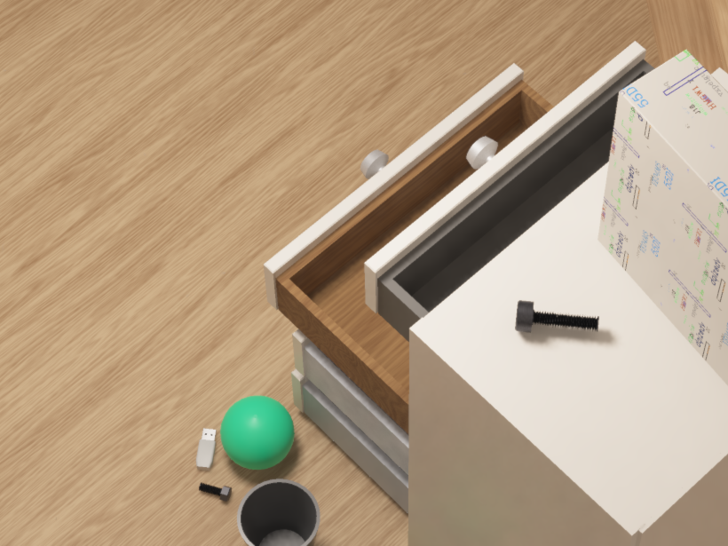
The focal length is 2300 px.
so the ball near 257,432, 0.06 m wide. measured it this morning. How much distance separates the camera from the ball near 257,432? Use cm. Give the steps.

Actual size = 6.0 cm, as given
Edges: (220, 432), (294, 432)
Size in the image = 294 - 220 = 74 px
Distance from the camera = focal length * actual size / size in the image = 2300 * 6.0 / 74 = 186.5 cm
